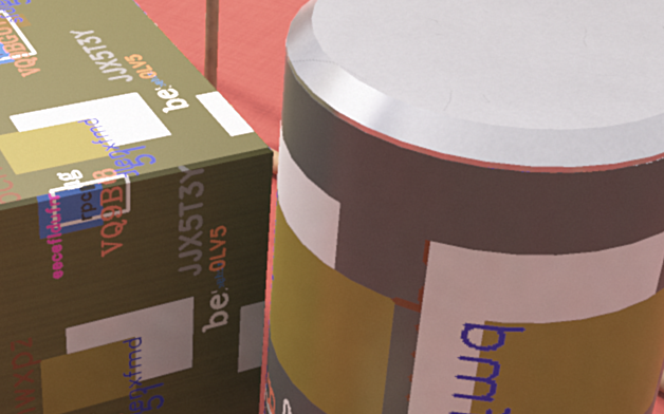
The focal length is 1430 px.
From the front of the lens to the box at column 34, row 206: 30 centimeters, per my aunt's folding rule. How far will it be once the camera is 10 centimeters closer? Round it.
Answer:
20 centimeters
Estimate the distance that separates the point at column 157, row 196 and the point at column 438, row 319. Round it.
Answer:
8 centimeters
